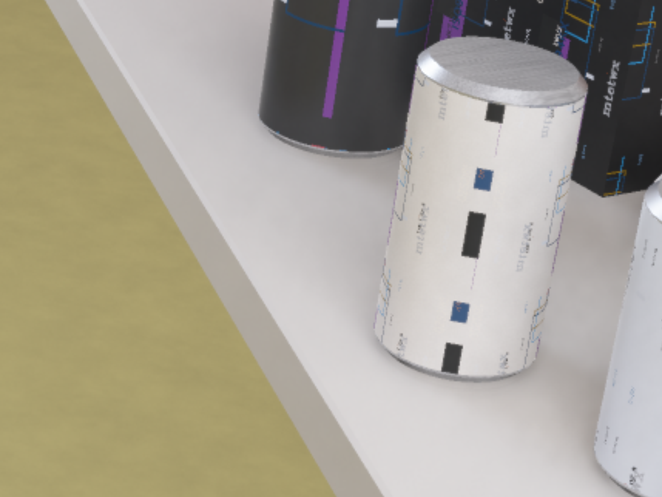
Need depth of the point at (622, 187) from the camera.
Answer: ~117.2 cm.
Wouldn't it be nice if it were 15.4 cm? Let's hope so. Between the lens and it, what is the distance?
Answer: ~117.2 cm.
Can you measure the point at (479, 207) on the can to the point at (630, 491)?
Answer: ~12.2 cm.
